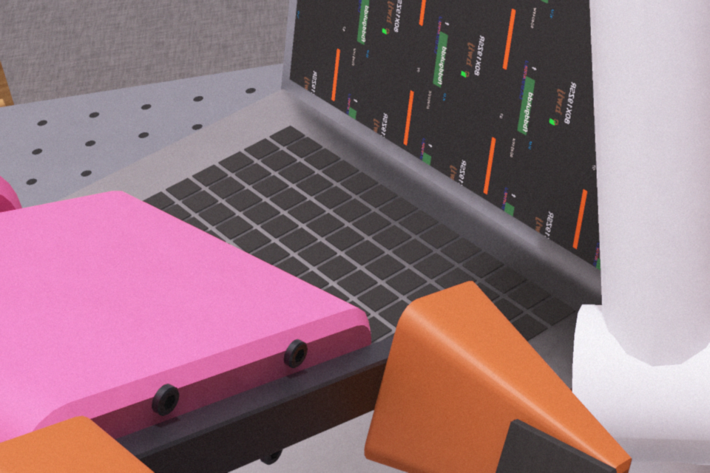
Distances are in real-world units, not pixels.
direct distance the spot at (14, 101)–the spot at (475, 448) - 223.3 cm
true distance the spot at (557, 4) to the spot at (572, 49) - 2.5 cm
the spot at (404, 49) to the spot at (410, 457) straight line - 69.4 cm
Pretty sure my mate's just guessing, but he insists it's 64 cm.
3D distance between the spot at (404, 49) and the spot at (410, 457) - 69.4 cm
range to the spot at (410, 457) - 30.6 cm
